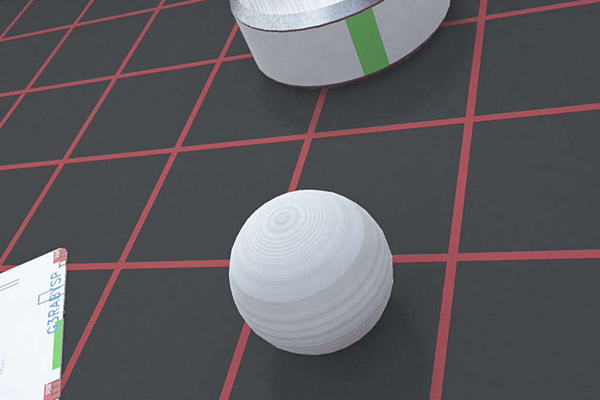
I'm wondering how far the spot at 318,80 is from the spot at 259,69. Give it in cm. About 4 cm
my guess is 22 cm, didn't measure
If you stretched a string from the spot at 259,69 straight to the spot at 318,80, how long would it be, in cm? About 4 cm
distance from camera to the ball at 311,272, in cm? About 17 cm
